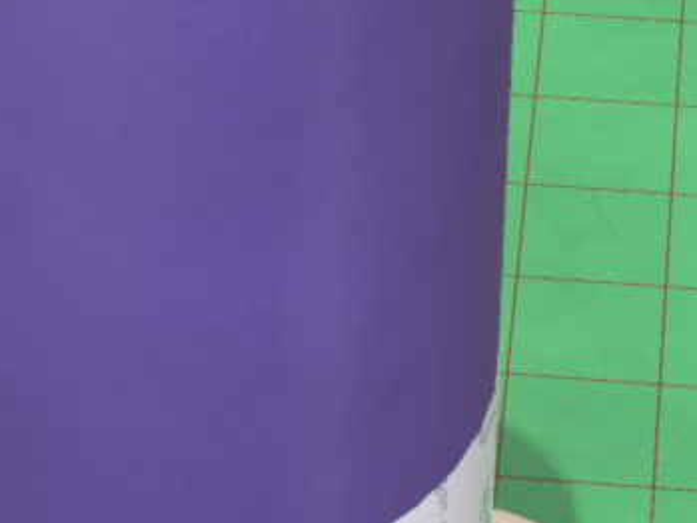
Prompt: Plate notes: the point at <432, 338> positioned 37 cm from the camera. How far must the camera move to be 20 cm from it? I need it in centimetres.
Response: 17 cm

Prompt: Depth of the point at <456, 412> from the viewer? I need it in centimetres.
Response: 38 cm

